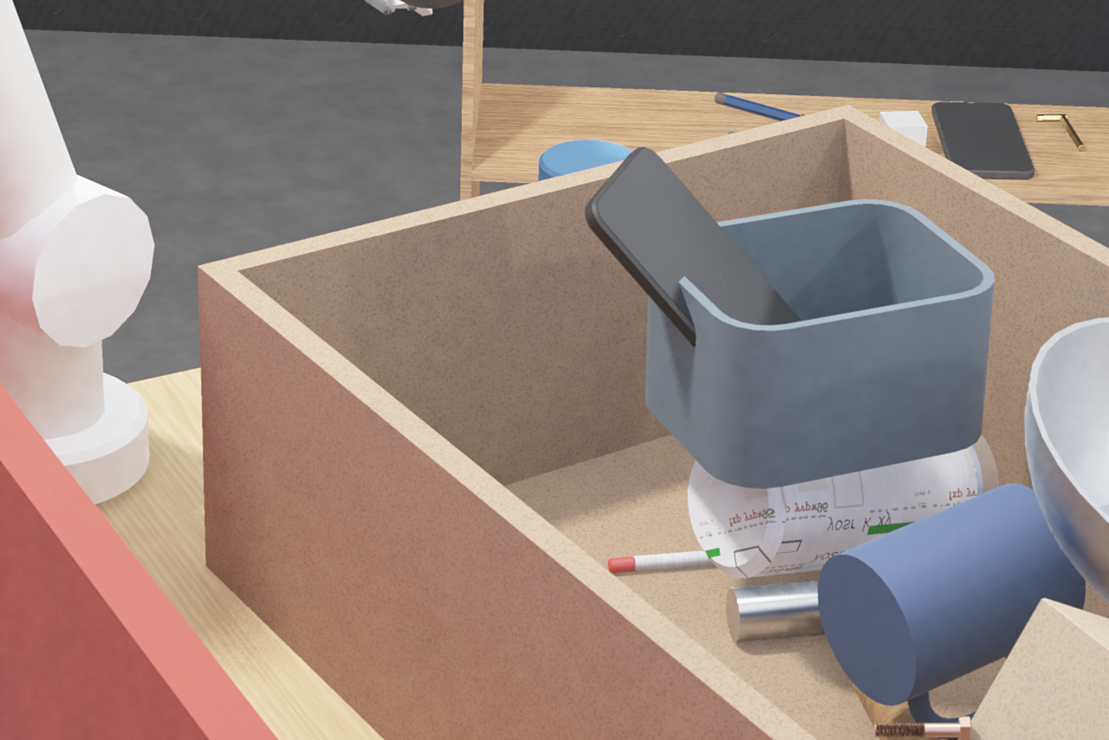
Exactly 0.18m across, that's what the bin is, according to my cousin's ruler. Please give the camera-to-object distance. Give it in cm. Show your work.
Actual span = 18.0 cm (as stated)
Edges: (646, 371), (991, 314)
Span in the image = √((991 − 646)² + (371 − 314)²) = 350 px
Focal length ≈ 3000 px
Distance from the camera = focal length × actual span / span in the image = 3000 × 18.0 / 350 = 154.3 cm
